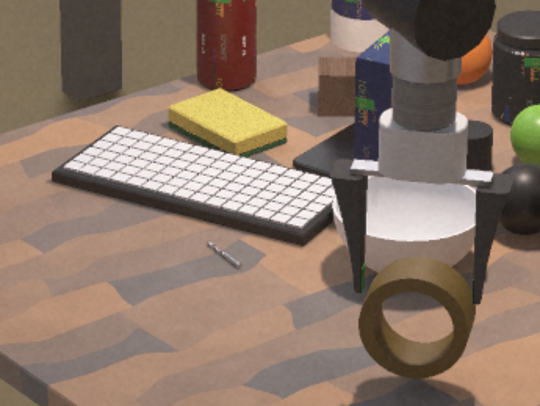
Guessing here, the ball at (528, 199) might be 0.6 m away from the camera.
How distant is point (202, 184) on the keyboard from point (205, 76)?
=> about 0.3 m
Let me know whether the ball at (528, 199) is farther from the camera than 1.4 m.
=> yes
